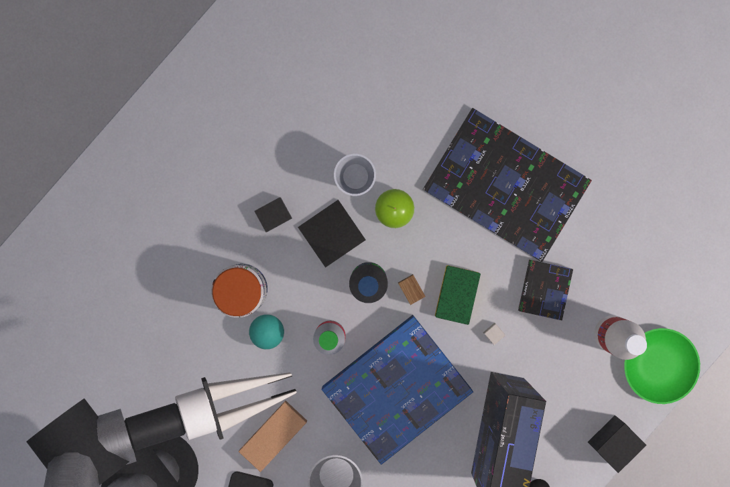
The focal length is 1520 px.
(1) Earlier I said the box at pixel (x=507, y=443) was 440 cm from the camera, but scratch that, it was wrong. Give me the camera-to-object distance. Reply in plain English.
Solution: The z-distance from the camera to the box at pixel (x=507, y=443) is 217 cm.
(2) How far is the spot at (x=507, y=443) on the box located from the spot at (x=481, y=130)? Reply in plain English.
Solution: The spot at (x=507, y=443) on the box and the spot at (x=481, y=130) are 56 cm apart.
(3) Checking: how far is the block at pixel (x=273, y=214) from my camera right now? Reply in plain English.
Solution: The camera sees the block at pixel (x=273, y=214) at a depth of 246 cm.
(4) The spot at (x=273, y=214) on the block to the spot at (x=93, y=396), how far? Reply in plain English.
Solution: Going straight from the spot at (x=273, y=214) on the block to the spot at (x=93, y=396) covers 42 cm.
